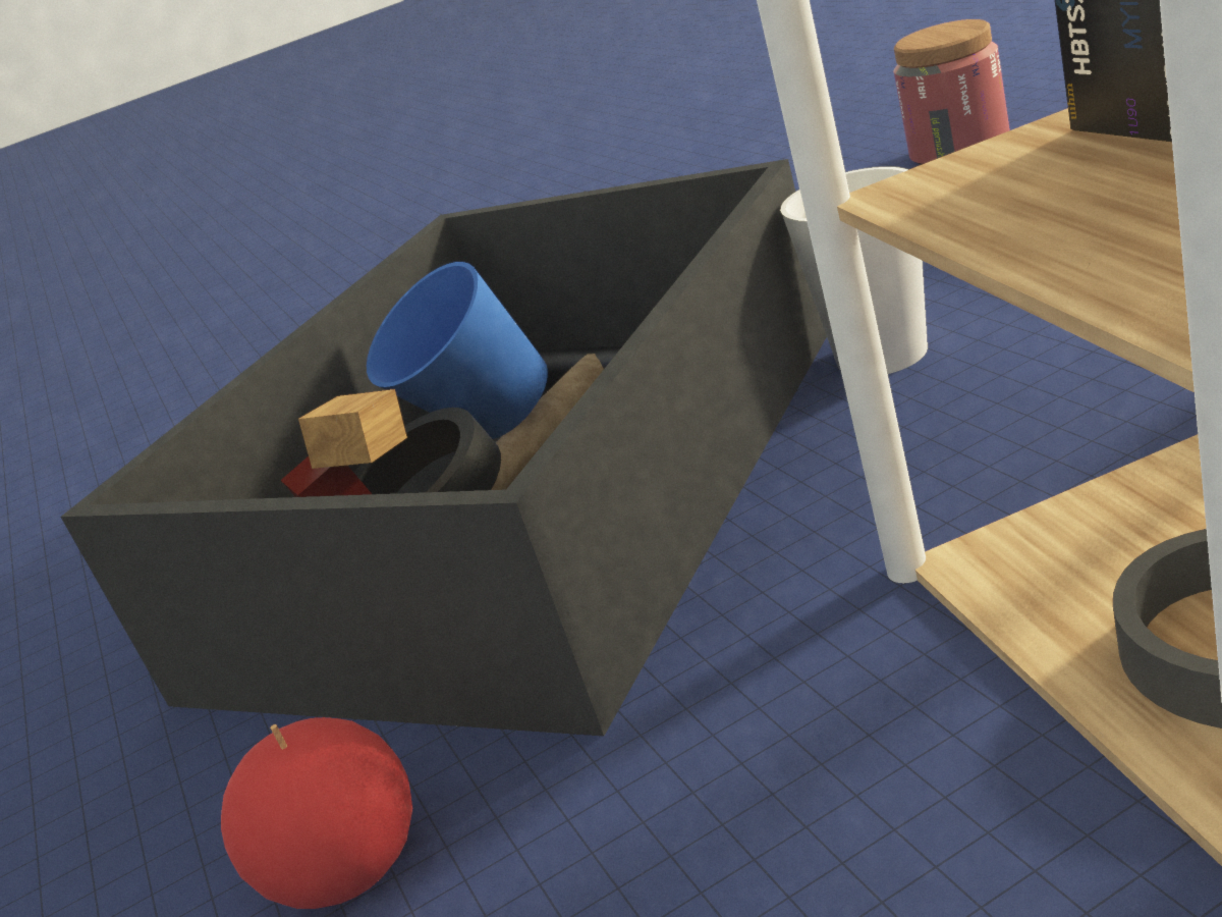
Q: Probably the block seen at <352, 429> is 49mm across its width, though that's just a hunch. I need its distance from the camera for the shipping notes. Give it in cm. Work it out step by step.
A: True size ≈ 5.2 cm
Edge pixels: (305, 441), (402, 417)
Apparent size = sqrt((402 - 305)^2 + (441 - 417)^2) = 100 px
Focal length ≈ 1280 px
Distance = focal length * true size / apparent size = 1280 * 5.2 / 100 = 66.6 cm
